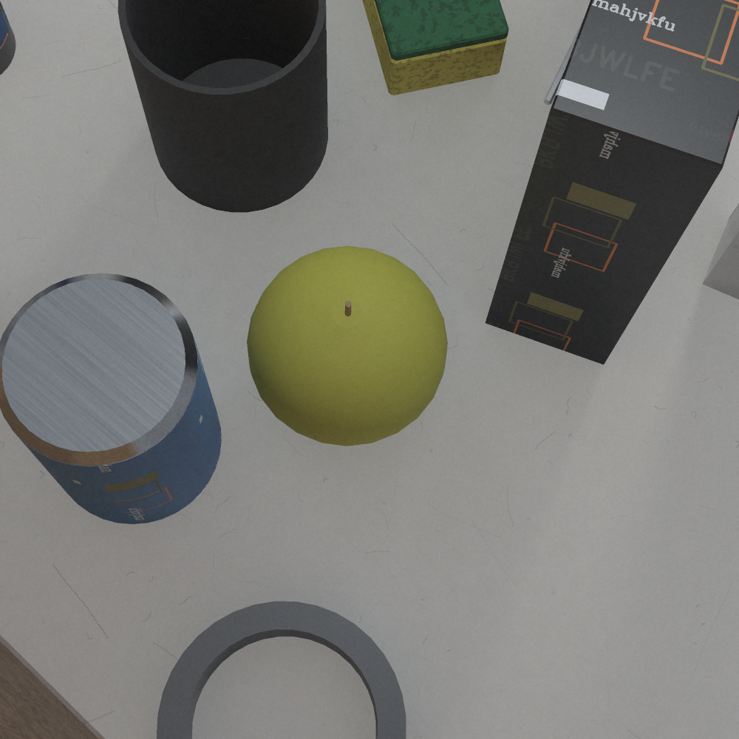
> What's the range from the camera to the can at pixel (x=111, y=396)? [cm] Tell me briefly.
The camera sees the can at pixel (x=111, y=396) at a depth of 46.6 cm.
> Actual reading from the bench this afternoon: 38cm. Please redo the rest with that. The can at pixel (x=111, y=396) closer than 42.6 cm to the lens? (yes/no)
Yes.
